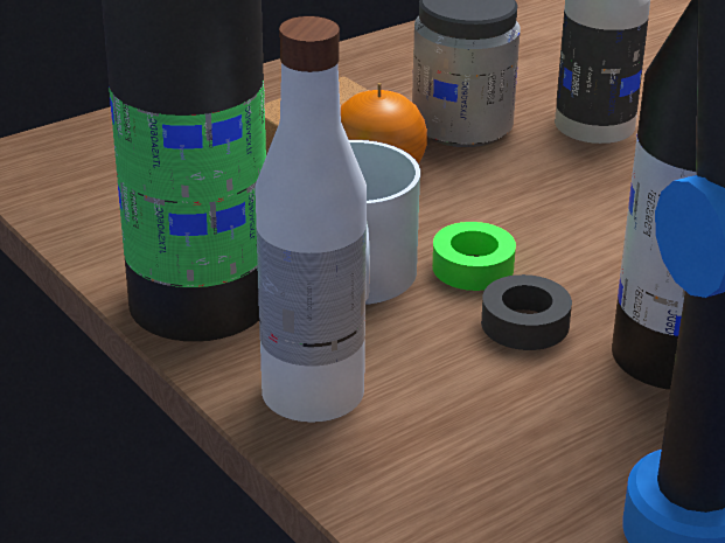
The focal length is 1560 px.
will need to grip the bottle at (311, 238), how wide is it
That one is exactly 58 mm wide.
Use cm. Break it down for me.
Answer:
Real size: about 5.8 cm, as given
So the width is 5.8 cm.
